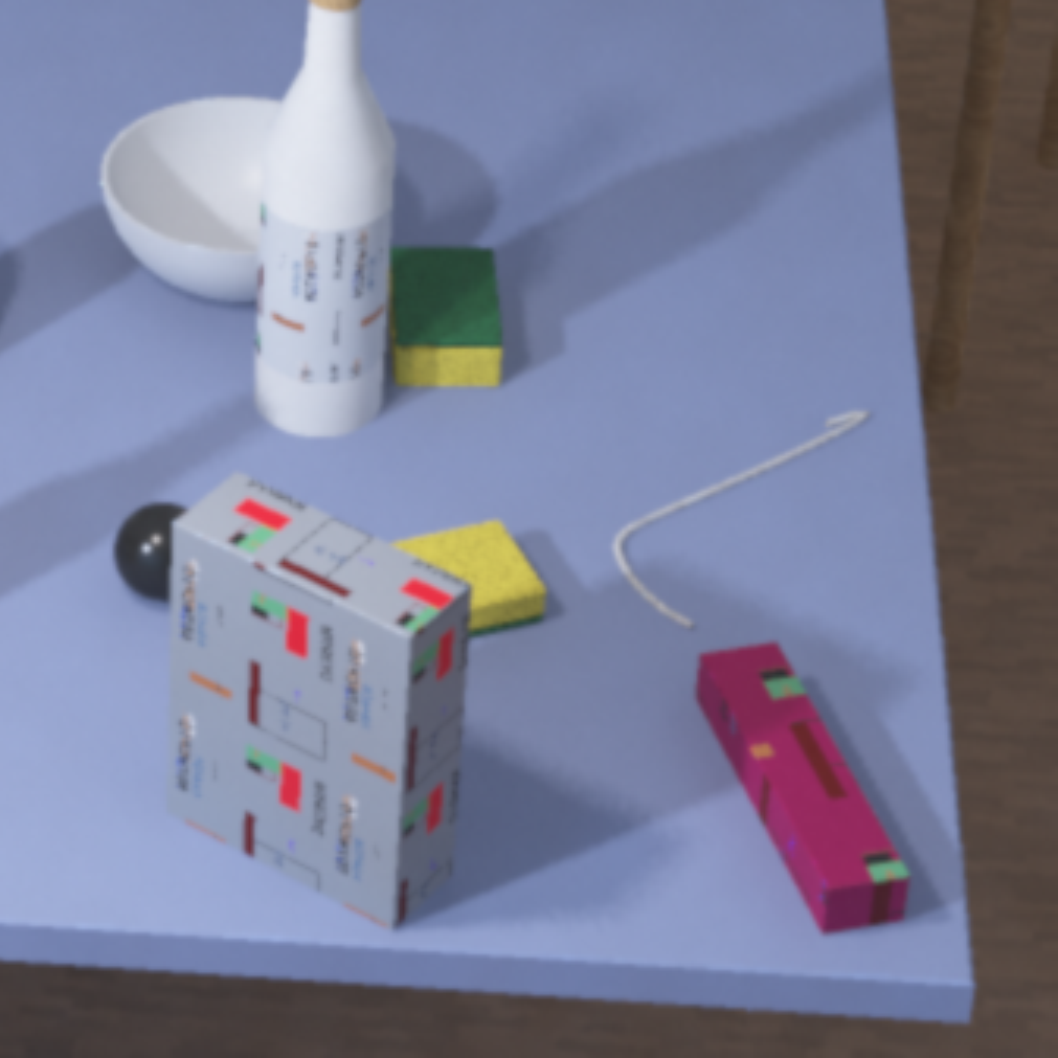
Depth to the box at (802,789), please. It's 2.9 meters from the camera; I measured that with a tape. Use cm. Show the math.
Depth = 290.0 cm (from the question)
So the depth is 290.0 cm.
